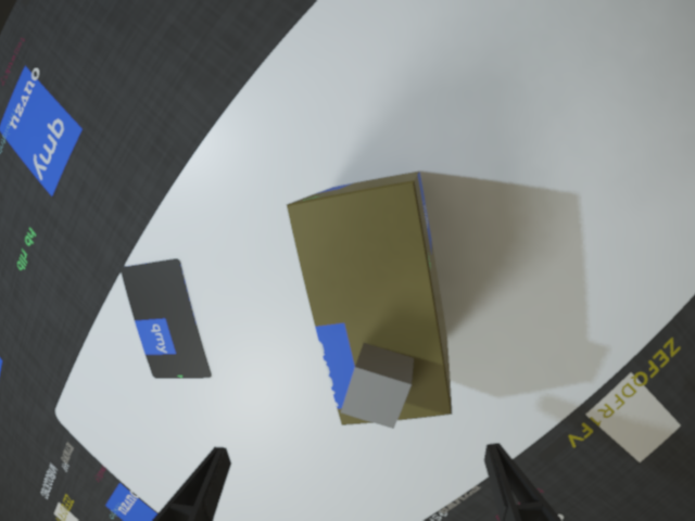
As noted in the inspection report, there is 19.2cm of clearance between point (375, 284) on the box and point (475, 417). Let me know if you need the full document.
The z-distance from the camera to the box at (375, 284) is 21.4cm.
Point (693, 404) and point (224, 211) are 44.7cm apart.
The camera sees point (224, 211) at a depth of 33.1cm.
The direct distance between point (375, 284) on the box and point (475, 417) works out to 19.2cm.
